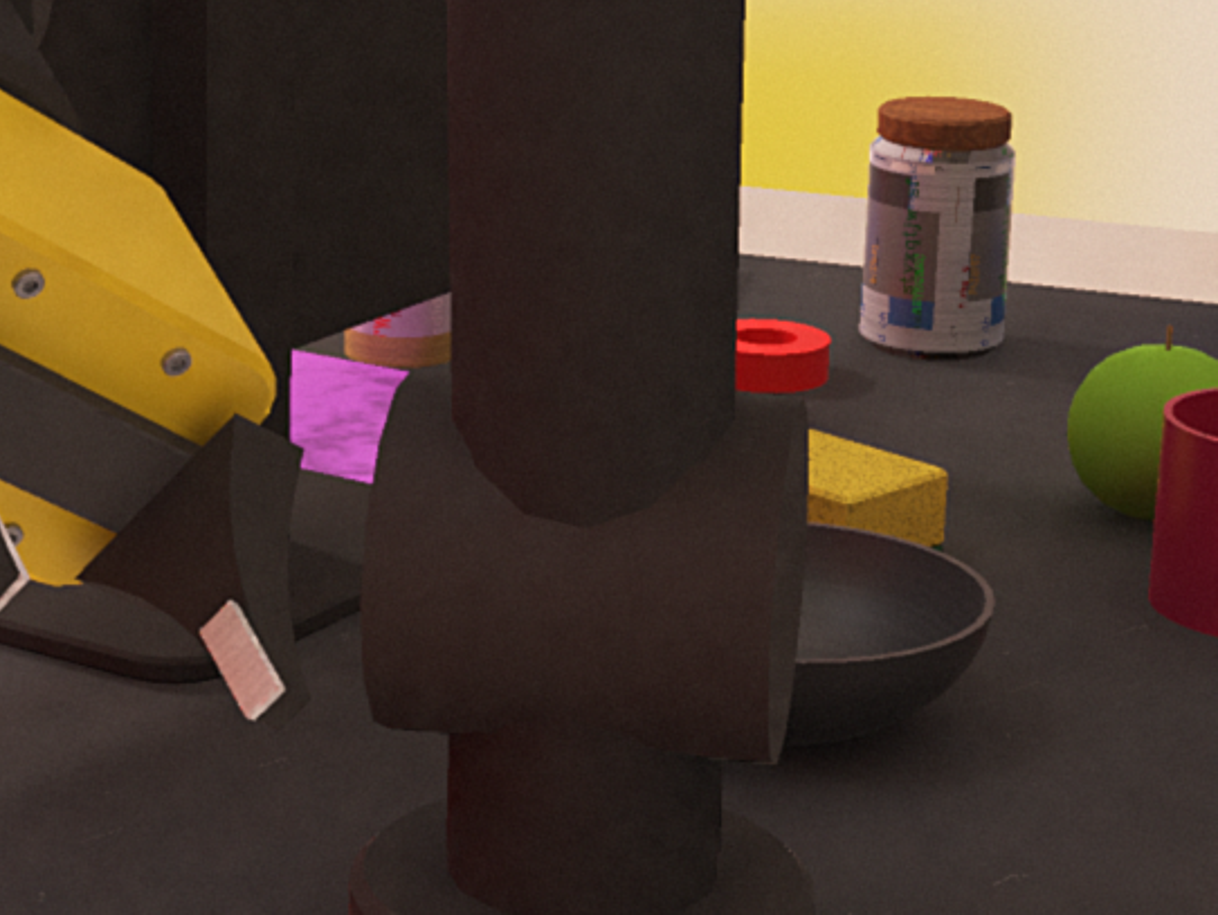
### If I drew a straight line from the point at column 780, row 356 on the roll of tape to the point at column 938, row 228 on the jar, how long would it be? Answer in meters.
about 0.11 m

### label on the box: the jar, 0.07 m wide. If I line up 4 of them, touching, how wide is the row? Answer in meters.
0.28 m

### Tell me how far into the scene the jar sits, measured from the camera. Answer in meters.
about 1.61 m

